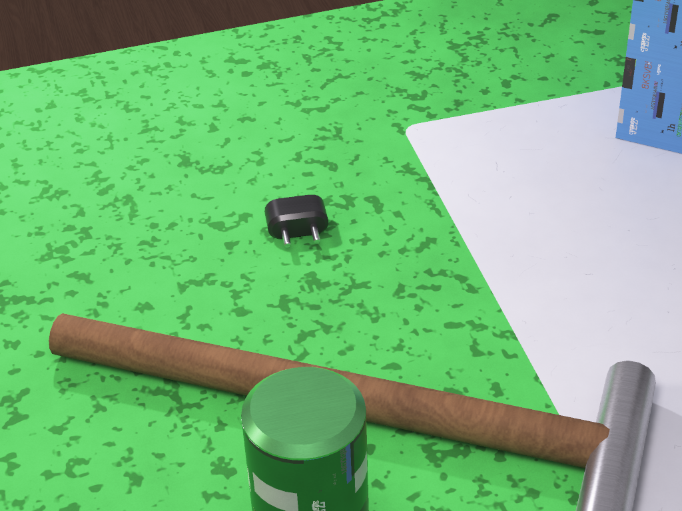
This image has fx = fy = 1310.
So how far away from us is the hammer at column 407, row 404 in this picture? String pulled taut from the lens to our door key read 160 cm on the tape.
~70.2 cm
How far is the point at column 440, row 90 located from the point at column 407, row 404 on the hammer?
~34.5 cm
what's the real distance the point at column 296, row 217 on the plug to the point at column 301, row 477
~31.7 cm
